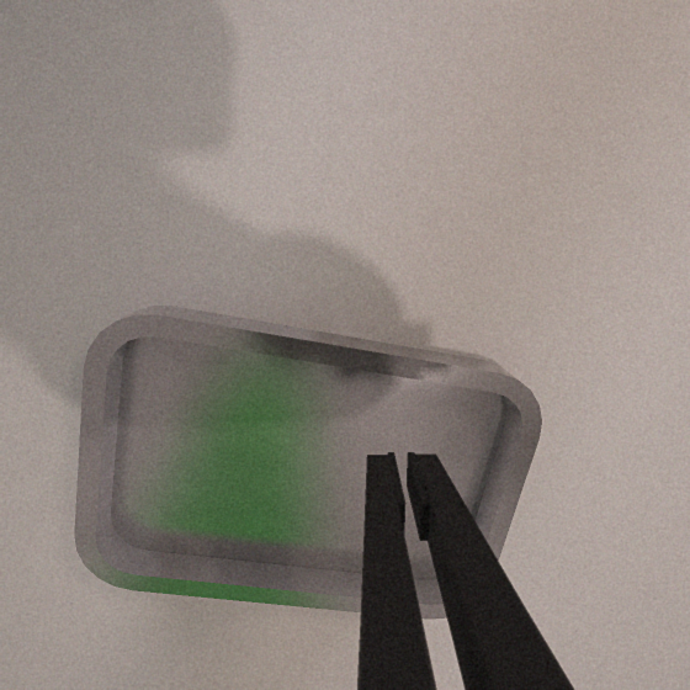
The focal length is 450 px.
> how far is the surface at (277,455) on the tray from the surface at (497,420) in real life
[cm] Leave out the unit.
9.3
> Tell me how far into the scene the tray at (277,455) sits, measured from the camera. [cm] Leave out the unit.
18.7
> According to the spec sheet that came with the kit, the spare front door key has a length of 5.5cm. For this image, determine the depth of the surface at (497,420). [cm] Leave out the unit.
19
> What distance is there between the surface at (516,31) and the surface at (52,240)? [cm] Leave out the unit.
17.7
